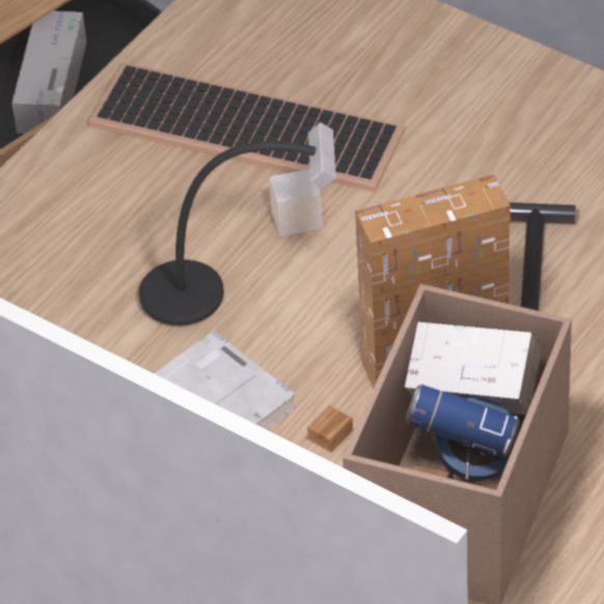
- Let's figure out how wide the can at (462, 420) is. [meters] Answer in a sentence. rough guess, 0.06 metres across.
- Edge to edge, the can at (462, 420) spans 0.05 metres.
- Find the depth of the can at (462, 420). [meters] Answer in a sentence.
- The distance from the camera to the can at (462, 420) is 3.71 metres.
